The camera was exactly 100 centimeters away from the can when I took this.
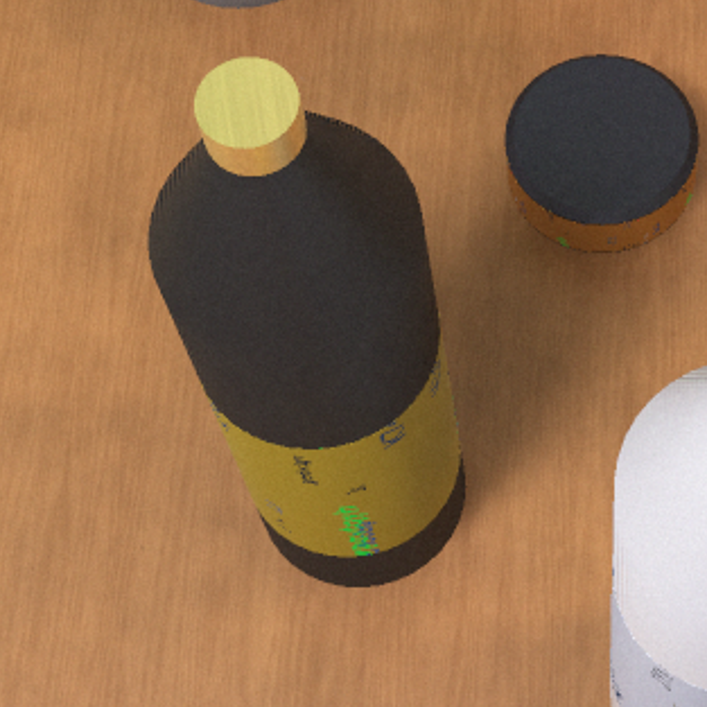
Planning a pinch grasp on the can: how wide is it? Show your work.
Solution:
Depth = 100.0 cm (given)
Opposite edges: (507, 153), (696, 153)
Size in the image = 696 − 507 = 189 px
Focal length ≈ 2070 px
Actual size = depth × size in the image ÷ focal length = 100.0 × 189 ÷ 2070 = 9.1 cm
